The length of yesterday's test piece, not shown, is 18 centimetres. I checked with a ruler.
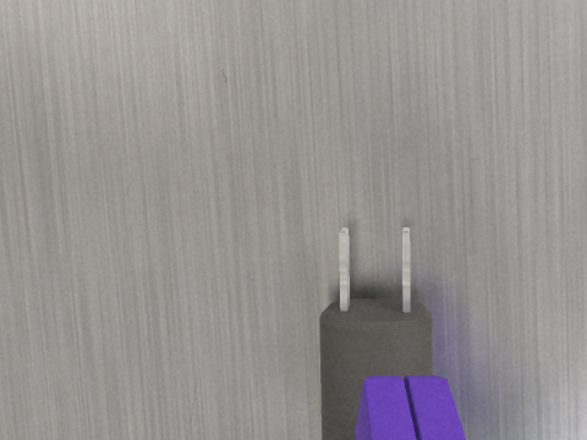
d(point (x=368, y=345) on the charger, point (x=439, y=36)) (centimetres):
7
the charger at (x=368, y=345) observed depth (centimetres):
14
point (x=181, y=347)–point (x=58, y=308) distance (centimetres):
3
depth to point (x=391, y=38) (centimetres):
15
